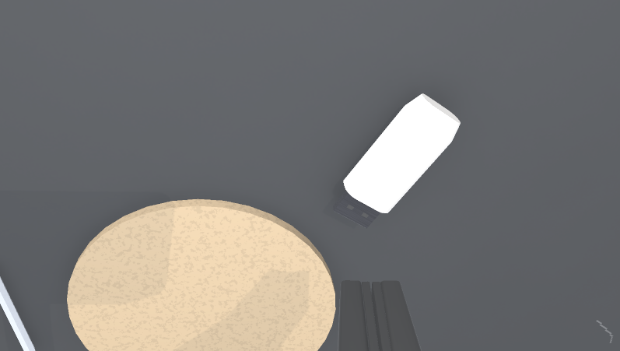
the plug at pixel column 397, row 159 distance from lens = 161 mm
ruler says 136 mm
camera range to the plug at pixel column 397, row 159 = 136 mm
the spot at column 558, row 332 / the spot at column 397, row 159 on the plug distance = 106 mm
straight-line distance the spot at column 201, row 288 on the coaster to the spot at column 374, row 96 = 78 mm
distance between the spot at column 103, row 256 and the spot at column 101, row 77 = 54 mm
